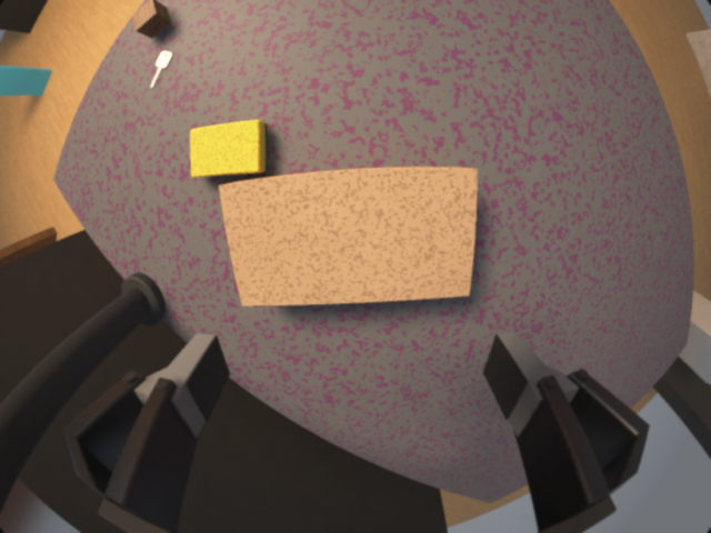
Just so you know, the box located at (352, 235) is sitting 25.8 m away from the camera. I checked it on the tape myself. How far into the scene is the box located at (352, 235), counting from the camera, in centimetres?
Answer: That 25.8 m doesn't fit this picture. I'd estimate 25.8 cm.
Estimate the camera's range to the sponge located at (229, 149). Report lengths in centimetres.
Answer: Approximately 25.9 cm.
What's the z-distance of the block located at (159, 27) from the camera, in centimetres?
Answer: Approximately 20.1 cm.
